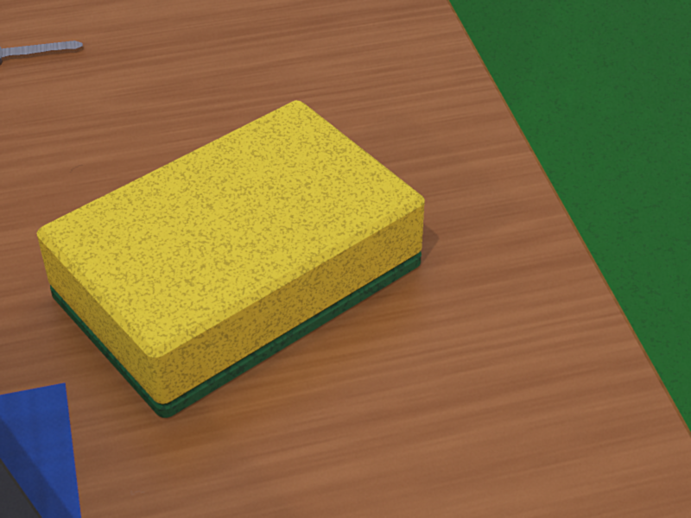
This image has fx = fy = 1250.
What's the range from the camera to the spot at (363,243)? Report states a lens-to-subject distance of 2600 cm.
Roughly 39.2 cm. The 2600 cm figure must have the wrong number or unit.
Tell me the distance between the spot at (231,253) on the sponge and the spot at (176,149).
9.5 cm.
